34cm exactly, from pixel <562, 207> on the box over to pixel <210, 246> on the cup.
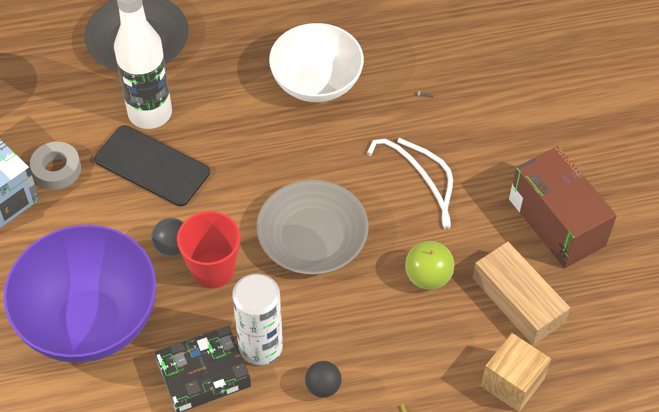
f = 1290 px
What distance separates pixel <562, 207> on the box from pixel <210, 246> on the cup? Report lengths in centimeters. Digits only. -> 34
